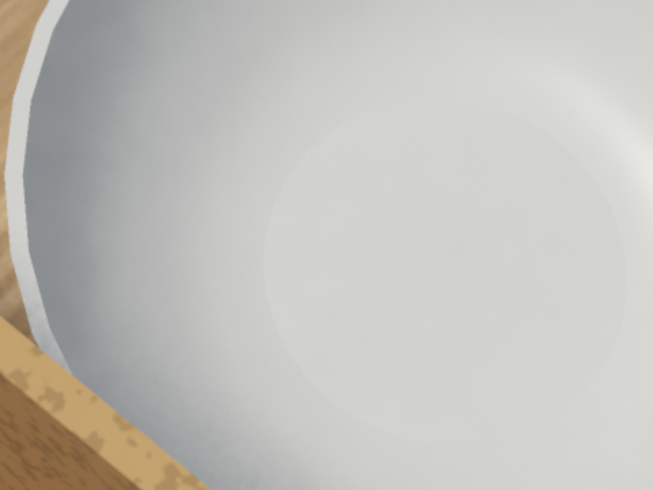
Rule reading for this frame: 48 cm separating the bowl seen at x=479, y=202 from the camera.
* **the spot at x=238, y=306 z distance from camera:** 47 cm
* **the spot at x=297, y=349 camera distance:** 47 cm
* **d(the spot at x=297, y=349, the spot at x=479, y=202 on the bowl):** 5 cm
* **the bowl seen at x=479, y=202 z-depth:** 48 cm
